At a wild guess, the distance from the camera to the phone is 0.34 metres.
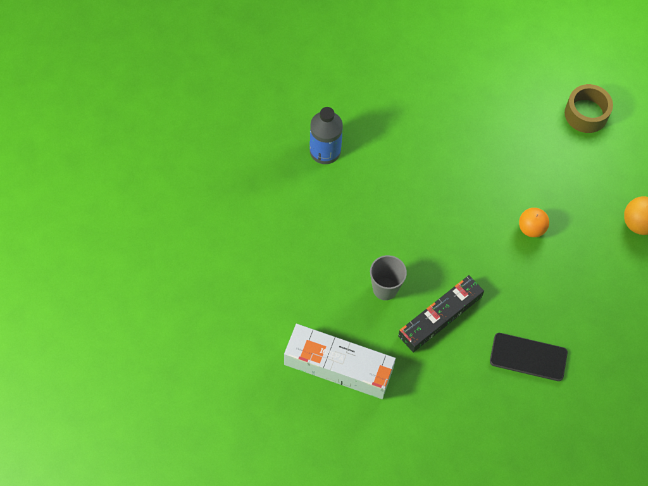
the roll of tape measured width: 0.1 metres.
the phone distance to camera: 2.48 metres.
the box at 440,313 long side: 0.2 metres.
